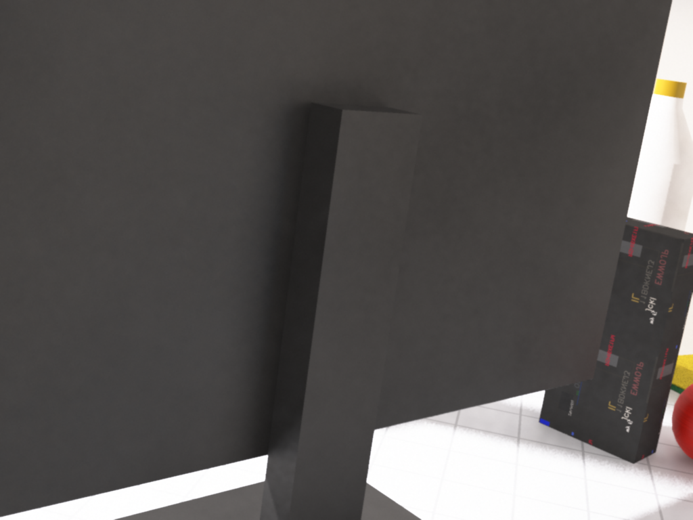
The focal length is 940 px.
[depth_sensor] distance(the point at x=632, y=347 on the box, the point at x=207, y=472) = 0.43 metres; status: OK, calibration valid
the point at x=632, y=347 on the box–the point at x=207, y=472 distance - 0.43 metres
